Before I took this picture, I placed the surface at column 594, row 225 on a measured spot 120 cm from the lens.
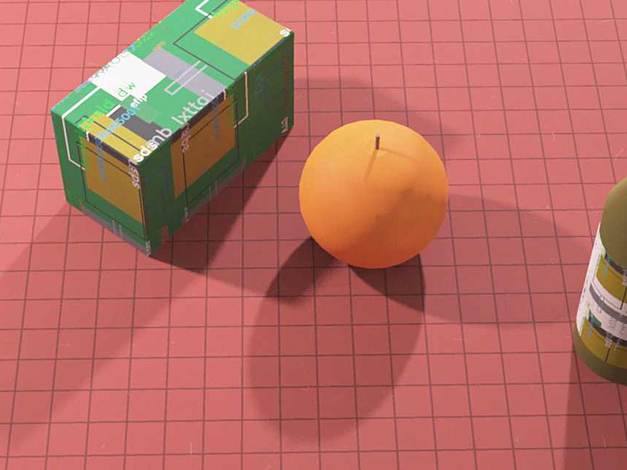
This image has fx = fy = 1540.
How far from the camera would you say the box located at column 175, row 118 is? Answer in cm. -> 112
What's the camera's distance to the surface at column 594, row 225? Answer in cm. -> 120
